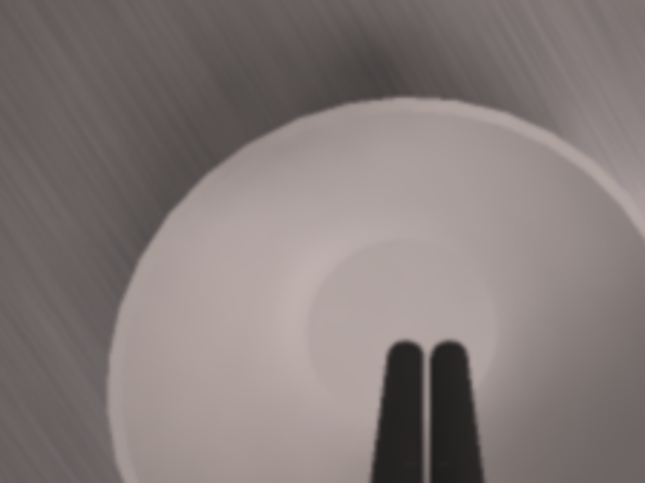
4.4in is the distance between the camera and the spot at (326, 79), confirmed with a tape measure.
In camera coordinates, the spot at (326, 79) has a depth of 4.4in.
